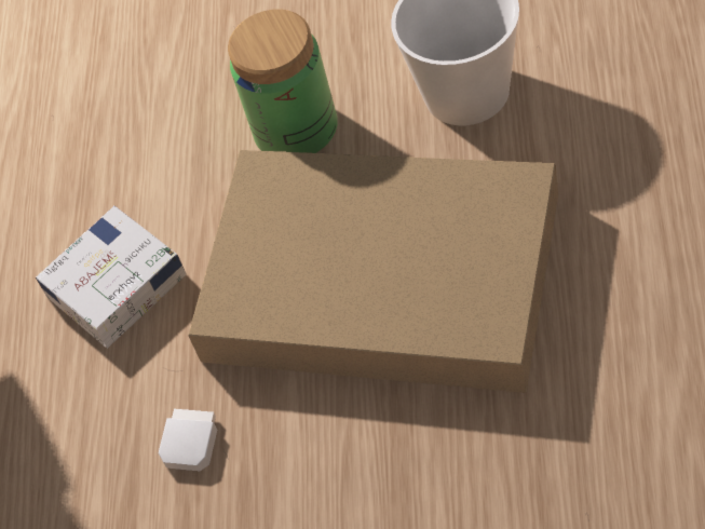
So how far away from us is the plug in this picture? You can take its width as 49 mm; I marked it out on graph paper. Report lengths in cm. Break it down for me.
Real size ≈ 4.9 cm (from the question)
Edge pixels: (162, 437), (214, 442)
Apparent size = √((214 − 162)² + (442 − 437)²) = 52 px
Focal length ≈ 1590 px
Depth = focal length × real size ÷ apparent size = 1590 × 4.9 ÷ 52 = 149.8 cm
